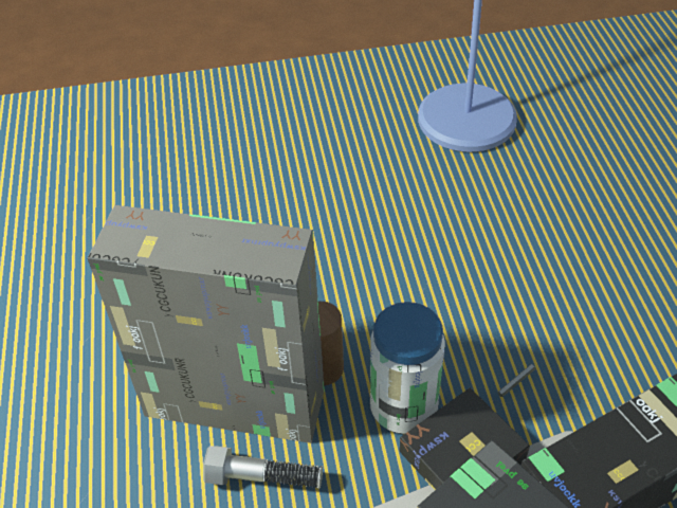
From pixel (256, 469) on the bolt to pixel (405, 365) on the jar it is 161 mm.
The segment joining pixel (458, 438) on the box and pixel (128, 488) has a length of 294 mm.
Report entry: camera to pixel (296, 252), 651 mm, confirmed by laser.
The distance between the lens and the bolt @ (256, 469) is 755 mm.
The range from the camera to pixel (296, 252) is 651 mm.
